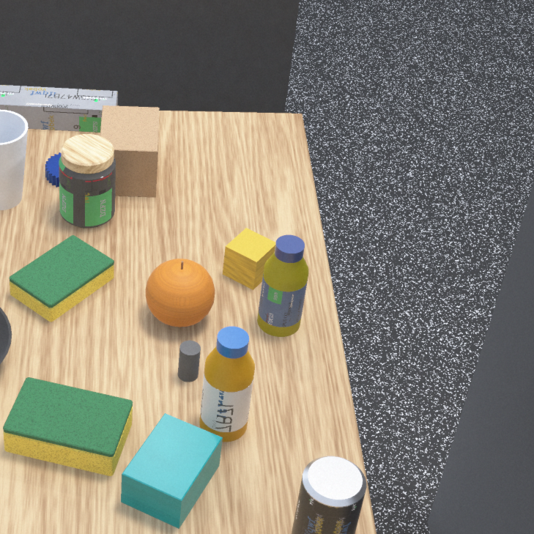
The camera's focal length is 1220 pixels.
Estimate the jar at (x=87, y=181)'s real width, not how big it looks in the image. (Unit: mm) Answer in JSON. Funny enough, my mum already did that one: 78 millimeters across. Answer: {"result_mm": 78}
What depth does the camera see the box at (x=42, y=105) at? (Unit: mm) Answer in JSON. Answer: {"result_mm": 1914}
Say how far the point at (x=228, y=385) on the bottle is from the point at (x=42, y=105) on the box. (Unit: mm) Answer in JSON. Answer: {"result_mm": 689}
